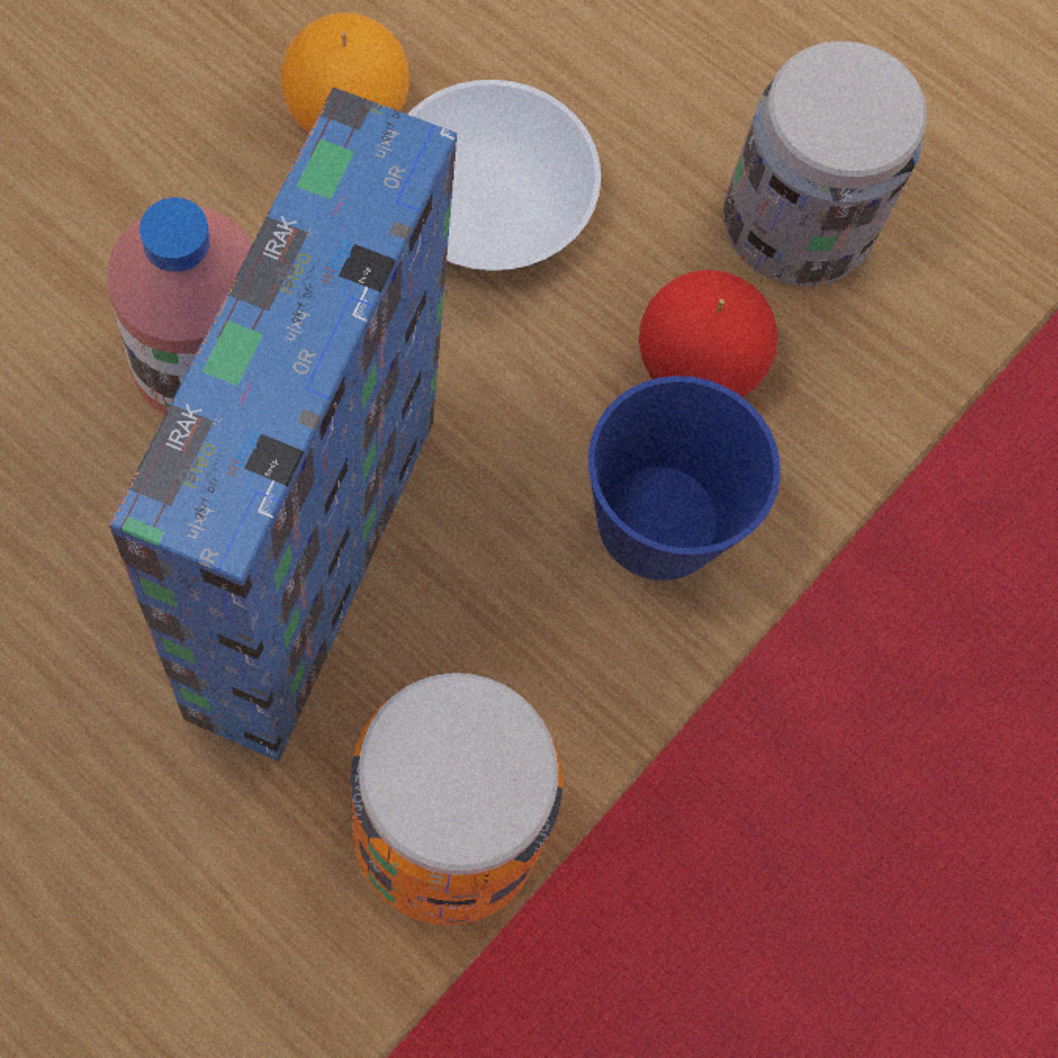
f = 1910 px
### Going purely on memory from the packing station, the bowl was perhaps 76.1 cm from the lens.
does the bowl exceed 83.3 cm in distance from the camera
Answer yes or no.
yes

